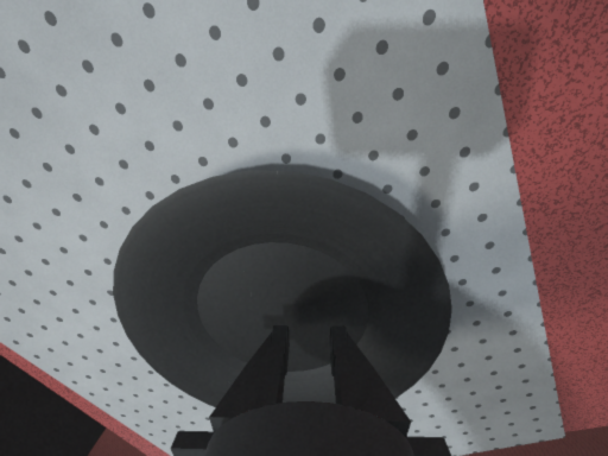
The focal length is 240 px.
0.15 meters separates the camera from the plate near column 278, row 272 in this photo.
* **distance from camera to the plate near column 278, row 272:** 0.15 meters
